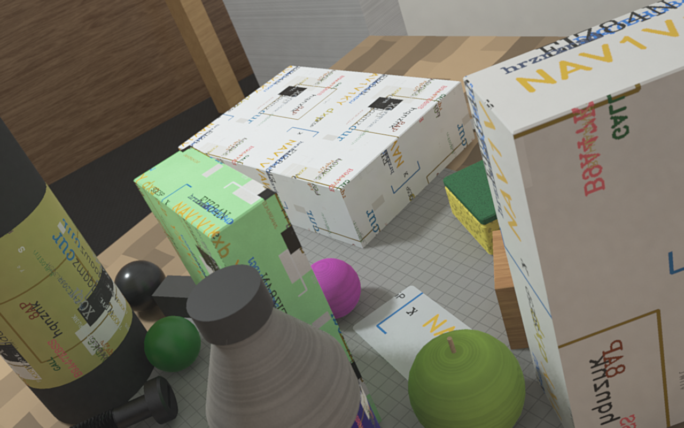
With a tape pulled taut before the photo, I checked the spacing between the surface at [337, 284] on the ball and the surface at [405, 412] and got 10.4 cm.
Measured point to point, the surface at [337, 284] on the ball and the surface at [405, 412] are 10.4 cm apart.
